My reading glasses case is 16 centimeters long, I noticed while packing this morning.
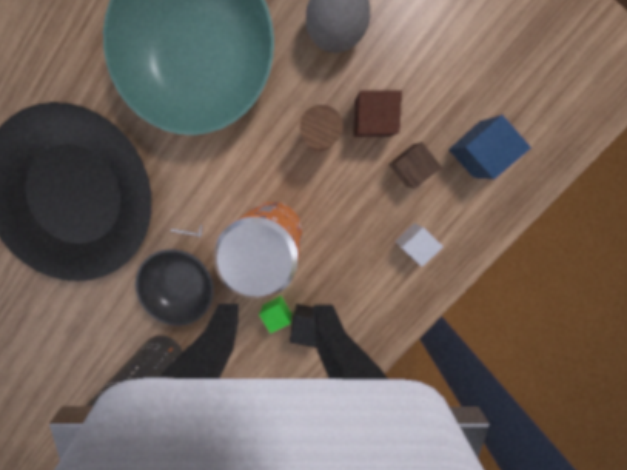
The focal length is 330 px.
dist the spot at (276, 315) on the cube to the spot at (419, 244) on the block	16.9 centimeters
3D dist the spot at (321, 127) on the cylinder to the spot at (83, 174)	27.4 centimeters
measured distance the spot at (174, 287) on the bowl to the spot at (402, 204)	27.7 centimeters
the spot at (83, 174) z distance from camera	34.9 centimeters
